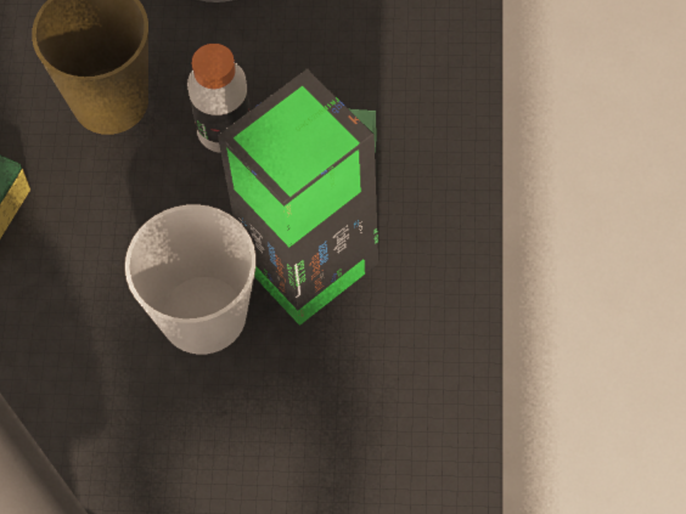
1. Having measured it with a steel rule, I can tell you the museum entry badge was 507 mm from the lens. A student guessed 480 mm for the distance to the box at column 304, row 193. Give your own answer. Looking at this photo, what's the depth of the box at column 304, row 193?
It's 1156 mm away.
